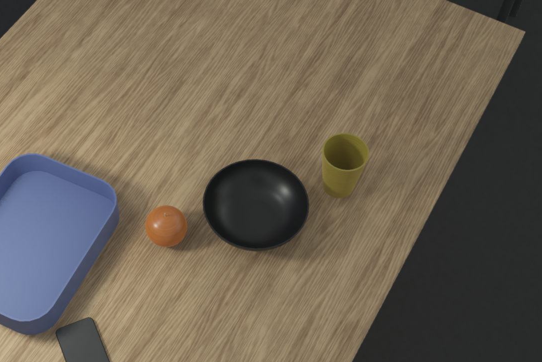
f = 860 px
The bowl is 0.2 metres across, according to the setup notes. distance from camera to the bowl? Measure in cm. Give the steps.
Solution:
Physical span = 20.0 cm, as given
Opposite edges: (202, 205), (309, 205)
Span in pixels = 309 - 202 = 107 px
Distance from the camera = focal length * physical span / span in pixels = 860 * 20.0 / 107 = 160.7 cm
